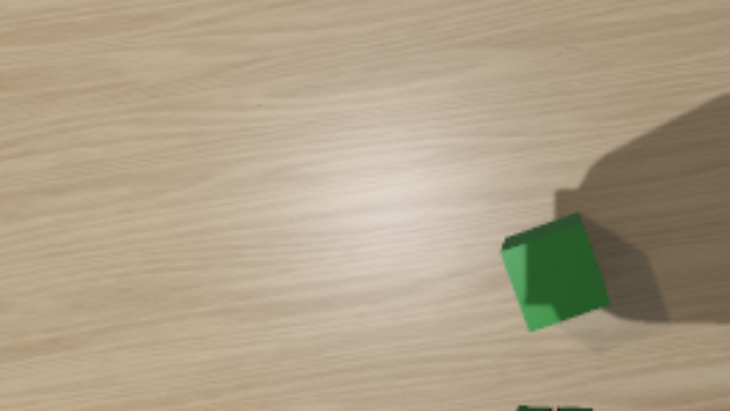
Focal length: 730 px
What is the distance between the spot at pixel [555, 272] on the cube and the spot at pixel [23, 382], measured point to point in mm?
Approximately 224 millimeters.

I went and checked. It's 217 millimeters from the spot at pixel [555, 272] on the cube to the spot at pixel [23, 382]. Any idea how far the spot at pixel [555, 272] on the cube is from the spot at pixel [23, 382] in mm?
217 millimeters.

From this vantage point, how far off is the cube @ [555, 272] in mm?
Approximately 247 millimeters.

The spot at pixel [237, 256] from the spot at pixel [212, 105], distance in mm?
Approximately 59 millimeters.

